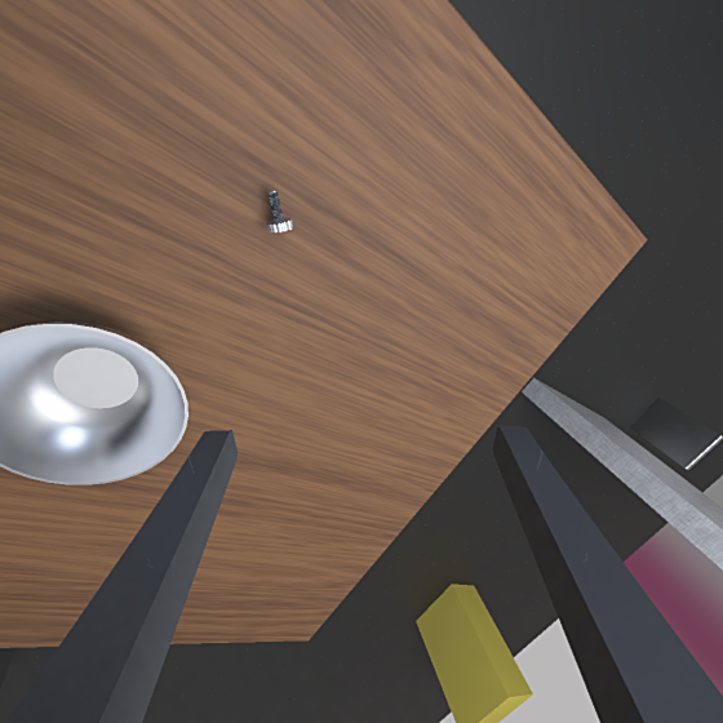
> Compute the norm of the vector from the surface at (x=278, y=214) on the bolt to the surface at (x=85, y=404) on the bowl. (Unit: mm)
280 mm.
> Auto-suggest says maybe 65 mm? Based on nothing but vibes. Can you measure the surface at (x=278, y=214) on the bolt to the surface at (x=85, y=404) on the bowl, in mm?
280 mm.
